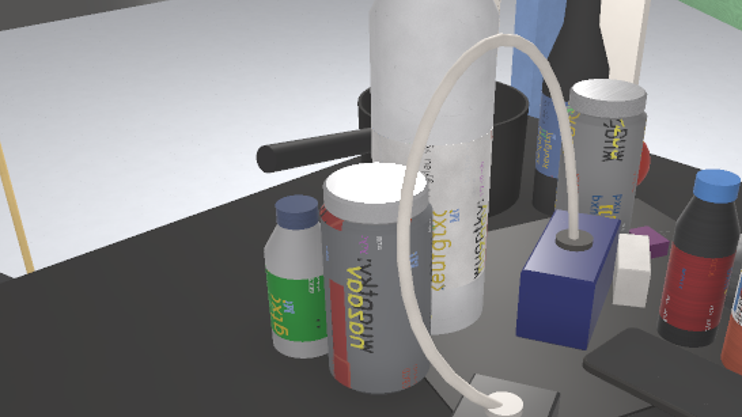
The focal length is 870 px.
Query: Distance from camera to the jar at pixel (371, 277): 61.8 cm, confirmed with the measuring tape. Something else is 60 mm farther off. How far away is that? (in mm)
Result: 678 mm
